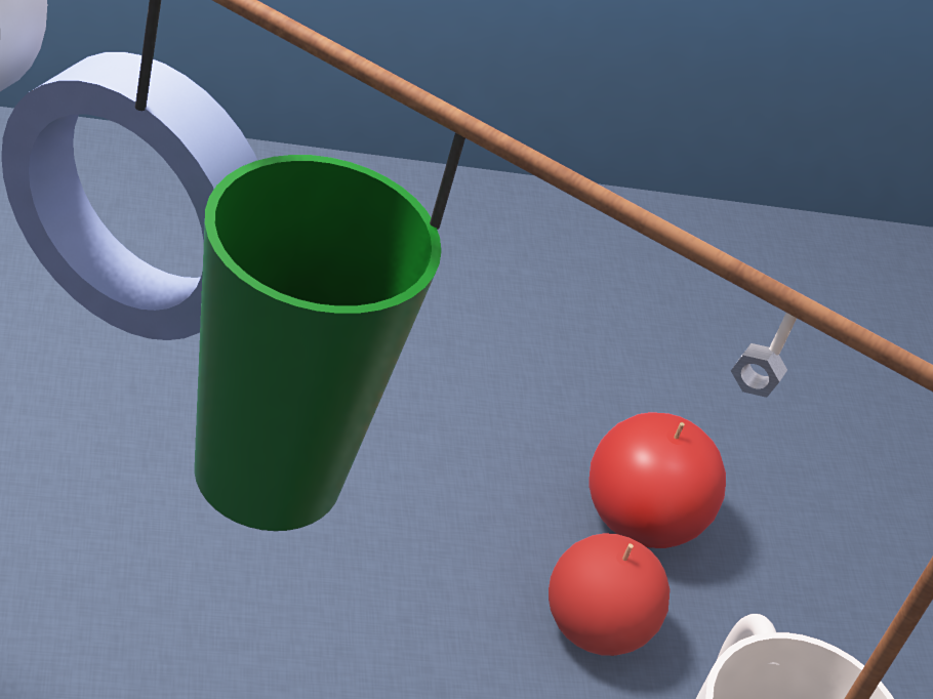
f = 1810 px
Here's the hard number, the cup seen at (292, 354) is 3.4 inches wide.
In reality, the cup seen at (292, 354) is 3.4 inches wide.
